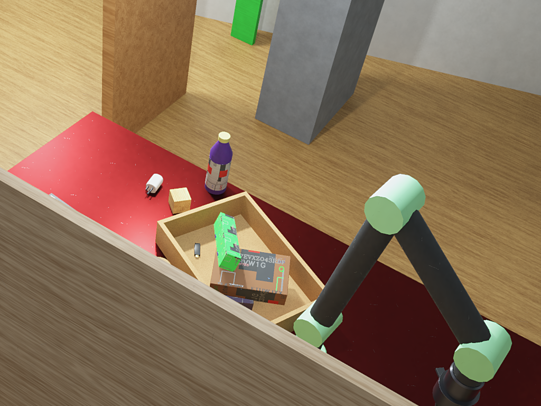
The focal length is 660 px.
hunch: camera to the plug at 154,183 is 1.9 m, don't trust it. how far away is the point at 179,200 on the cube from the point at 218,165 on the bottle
0.14 m.
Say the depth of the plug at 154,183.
1.76 m.
